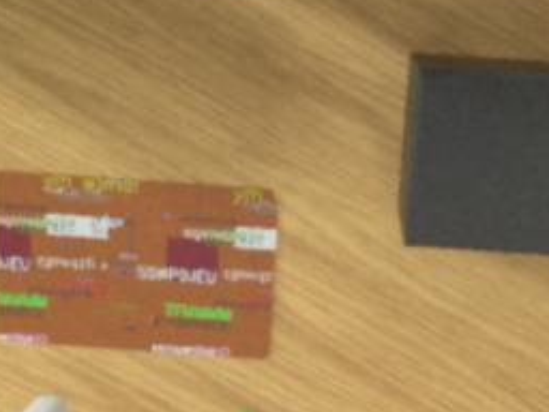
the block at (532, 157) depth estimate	26.3 centimeters
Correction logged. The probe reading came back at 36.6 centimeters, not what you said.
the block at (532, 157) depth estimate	36.6 centimeters
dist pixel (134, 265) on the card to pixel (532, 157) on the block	17.7 centimeters
